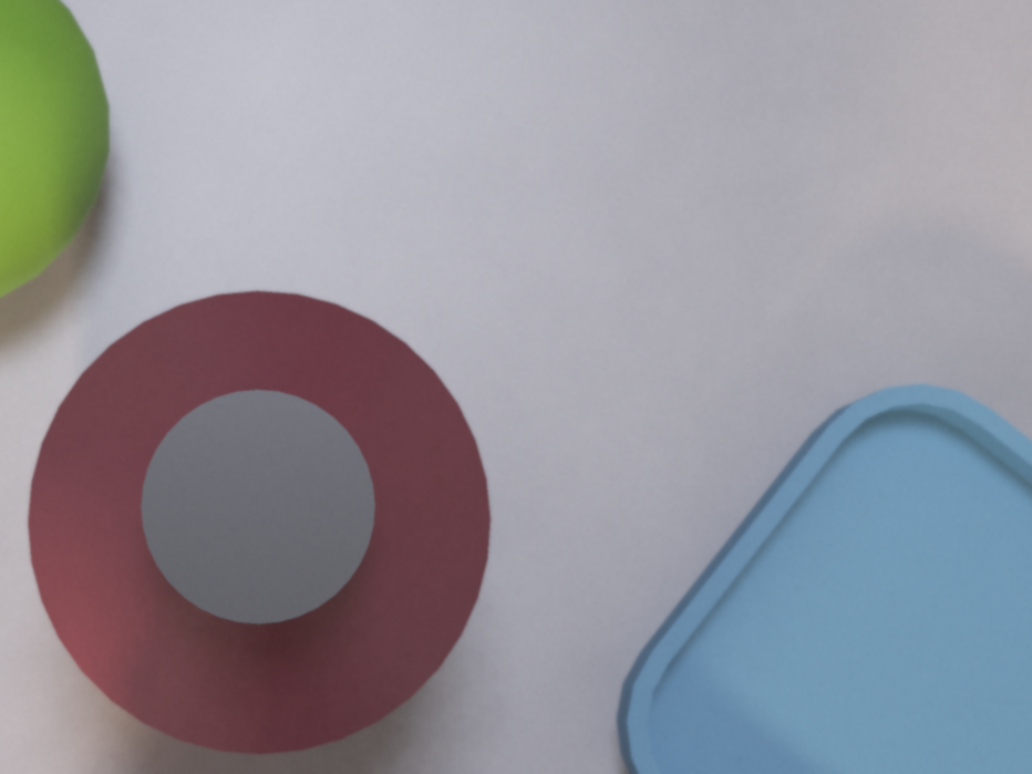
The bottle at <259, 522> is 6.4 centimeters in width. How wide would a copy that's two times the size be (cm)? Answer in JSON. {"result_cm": 12.8}
